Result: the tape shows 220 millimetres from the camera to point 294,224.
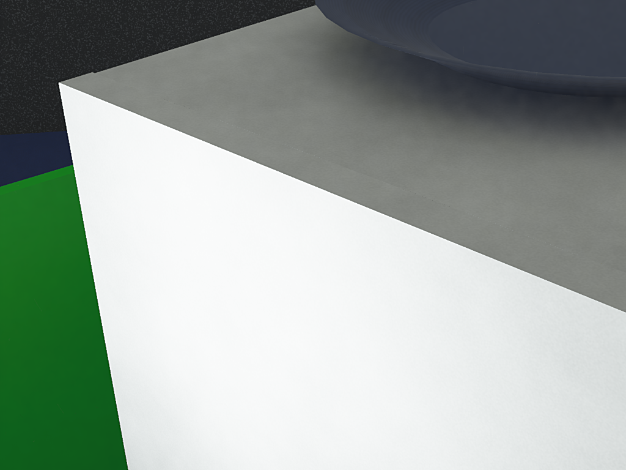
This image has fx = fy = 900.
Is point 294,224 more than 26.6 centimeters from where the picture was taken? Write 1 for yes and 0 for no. 0
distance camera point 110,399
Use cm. 87.5
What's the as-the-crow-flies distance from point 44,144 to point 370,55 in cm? 224.4
